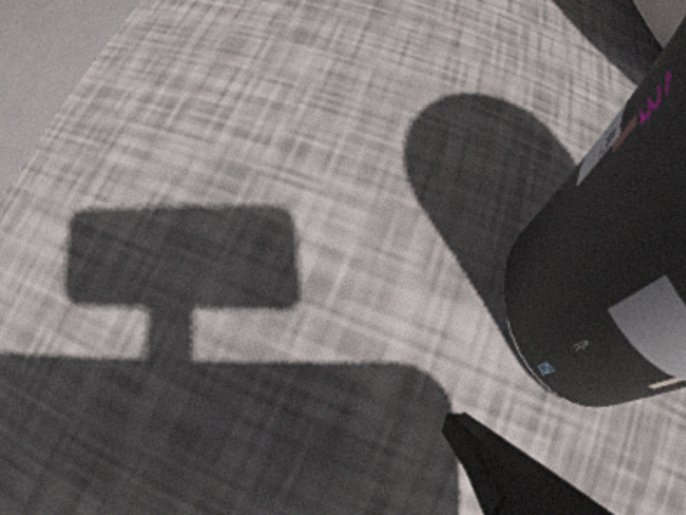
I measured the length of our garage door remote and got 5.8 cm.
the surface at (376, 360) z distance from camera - 14.4 cm
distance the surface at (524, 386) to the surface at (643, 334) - 5.8 cm
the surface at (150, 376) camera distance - 13.6 cm
